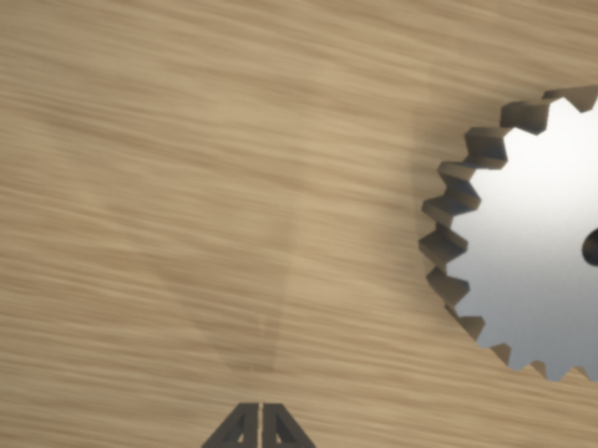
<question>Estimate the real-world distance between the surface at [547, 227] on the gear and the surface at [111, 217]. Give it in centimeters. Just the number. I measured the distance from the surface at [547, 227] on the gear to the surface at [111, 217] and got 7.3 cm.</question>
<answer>7.3</answer>
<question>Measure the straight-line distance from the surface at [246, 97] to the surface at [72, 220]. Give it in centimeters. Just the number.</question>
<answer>3.9</answer>
